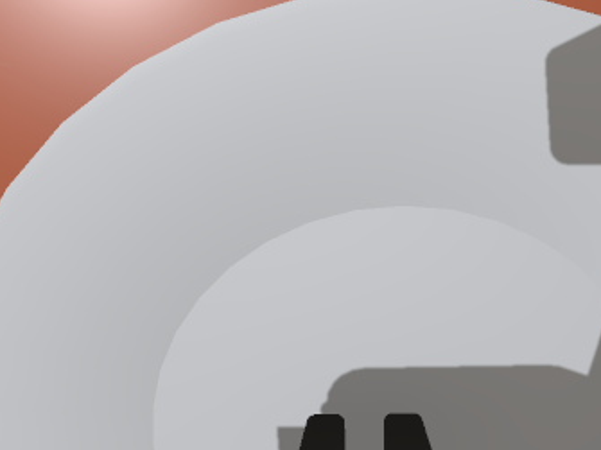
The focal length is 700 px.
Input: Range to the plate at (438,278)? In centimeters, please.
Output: about 17 cm
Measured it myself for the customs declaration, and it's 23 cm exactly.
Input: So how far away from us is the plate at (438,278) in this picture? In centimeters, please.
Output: 23 cm
